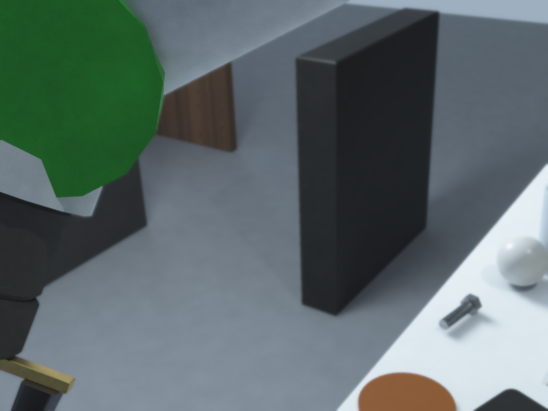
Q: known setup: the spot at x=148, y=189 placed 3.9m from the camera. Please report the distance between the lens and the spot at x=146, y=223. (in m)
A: 3.523m
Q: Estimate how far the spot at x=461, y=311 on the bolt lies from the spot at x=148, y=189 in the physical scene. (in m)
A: 2.995m
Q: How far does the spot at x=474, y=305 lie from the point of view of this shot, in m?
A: 1.072m
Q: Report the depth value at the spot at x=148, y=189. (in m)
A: 3.9m
